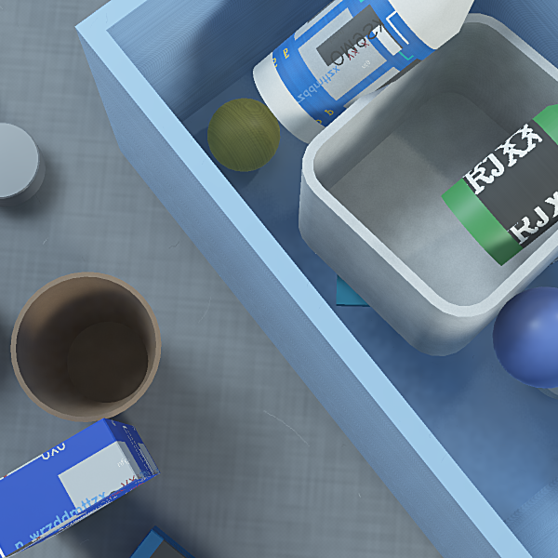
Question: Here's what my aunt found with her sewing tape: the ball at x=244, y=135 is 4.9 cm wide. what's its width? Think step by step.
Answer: True size ≈ 4.9 cm (given)
No estimate is needed, so the answer is 4.9 cm.
